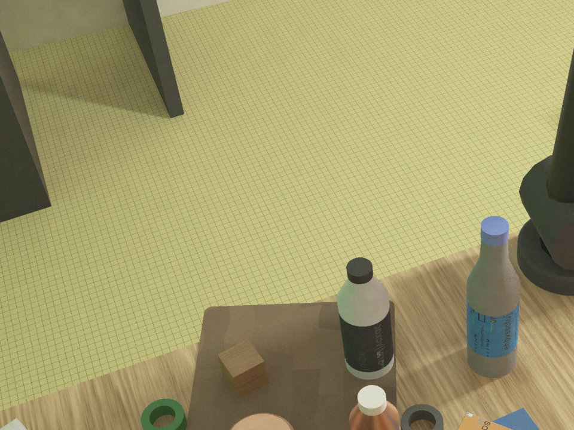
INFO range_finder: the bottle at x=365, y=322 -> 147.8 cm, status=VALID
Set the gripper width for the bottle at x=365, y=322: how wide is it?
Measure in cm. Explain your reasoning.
Distance from the camera = 147.8 cm (from the question)
Endpoints: (339, 321), (390, 315)
Apparent span = √((390 − 339)² + (321 − 315)²) = 51 px
Focal length ≈ 1010 px
Actual span = distance from the camera × apparent span / focal length = 147.8 × 51 / 1010 = 7.5 cm
